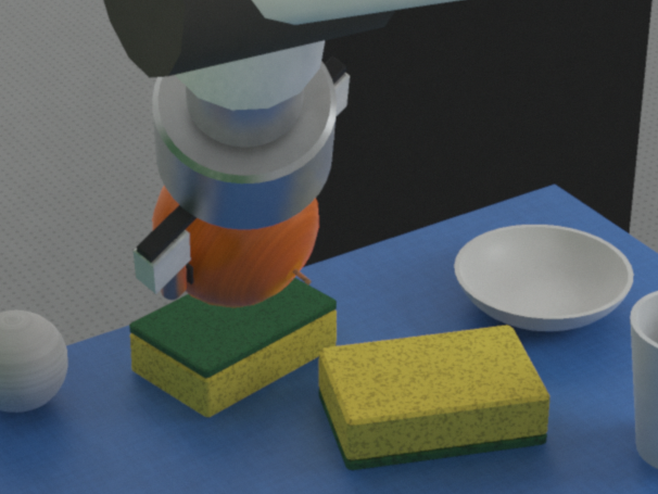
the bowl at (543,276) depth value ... 48.4 inches
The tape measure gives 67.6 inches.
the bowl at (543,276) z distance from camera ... 67.6 inches
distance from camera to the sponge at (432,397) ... 58.7 inches
